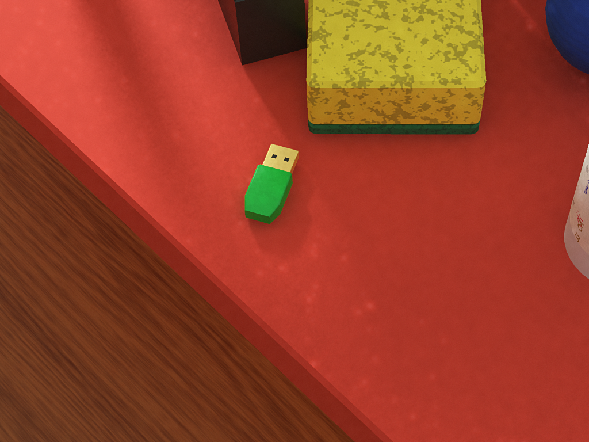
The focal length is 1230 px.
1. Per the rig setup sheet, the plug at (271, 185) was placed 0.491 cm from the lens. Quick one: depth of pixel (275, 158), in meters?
The depth is 0.5 metres.
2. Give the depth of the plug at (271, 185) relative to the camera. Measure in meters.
0.491 cm can't be right. It looks like about 0.491 metres.
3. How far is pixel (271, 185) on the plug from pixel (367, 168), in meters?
They're about 0.042 metres apart.
